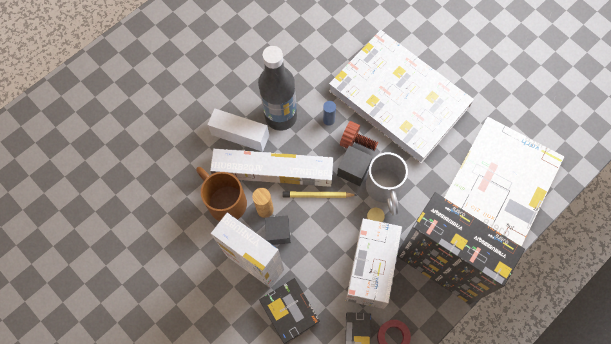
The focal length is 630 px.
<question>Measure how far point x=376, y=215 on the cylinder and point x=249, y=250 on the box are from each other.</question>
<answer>Roughly 26 cm in a straight line.</answer>
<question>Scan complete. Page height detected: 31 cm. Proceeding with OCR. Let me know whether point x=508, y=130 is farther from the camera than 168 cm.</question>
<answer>No</answer>
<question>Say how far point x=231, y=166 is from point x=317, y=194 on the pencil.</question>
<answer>Roughly 16 cm.</answer>
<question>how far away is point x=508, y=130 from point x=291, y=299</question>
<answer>Estimated: 50 cm.</answer>
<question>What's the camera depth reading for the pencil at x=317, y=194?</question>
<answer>That's 111 cm.</answer>
